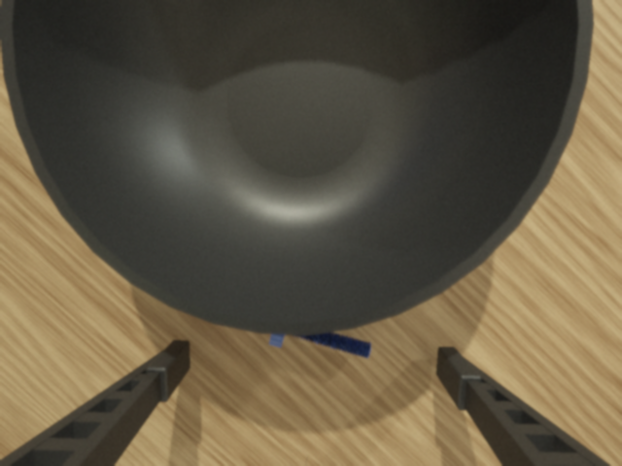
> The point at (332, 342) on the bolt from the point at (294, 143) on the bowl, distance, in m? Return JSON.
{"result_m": 0.07}
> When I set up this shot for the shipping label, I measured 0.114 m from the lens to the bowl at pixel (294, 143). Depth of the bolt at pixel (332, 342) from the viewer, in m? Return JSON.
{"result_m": 0.116}
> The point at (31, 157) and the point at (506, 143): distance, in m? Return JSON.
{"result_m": 0.114}
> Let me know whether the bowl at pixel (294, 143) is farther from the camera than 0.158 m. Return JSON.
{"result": false}
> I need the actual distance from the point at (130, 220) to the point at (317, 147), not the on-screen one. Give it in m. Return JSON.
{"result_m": 0.062}
